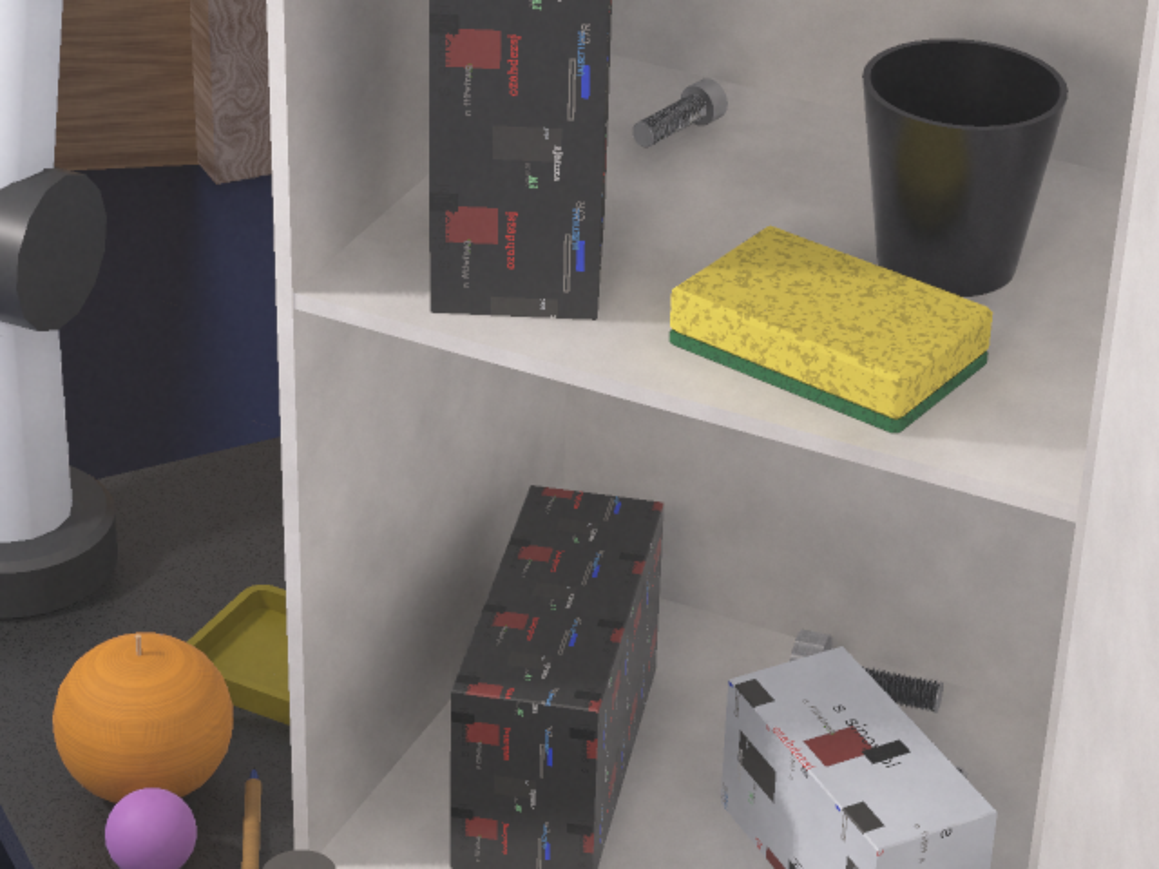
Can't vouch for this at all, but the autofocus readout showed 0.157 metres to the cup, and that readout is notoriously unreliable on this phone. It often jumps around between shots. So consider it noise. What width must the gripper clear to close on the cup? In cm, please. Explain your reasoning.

Depth ≈ 118.6 cm
Edge pixels: (868, 137), (1038, 187)
Size in the image = √((1038 - 868)² + (187 - 137)²) = 177 px
Focal length ≈ 3010 px
Real size = depth × size in the image / focal length = 118.6 × 177 / 3010 = 7.0 cm
